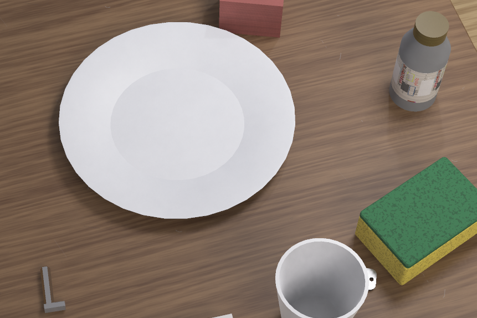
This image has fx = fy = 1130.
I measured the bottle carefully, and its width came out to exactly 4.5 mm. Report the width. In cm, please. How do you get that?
4.5 mm can't be right, so I'll go by the picture.
Distance ≈ 103.3 cm
Edges: (397, 53), (445, 68)
Span in pixels = √((445 - 397)² + (68 - 53)²) = 50 px
Actual span = distance · span in pixels / focal length = 103.3 · 50 / 1130 = 4.6 cm
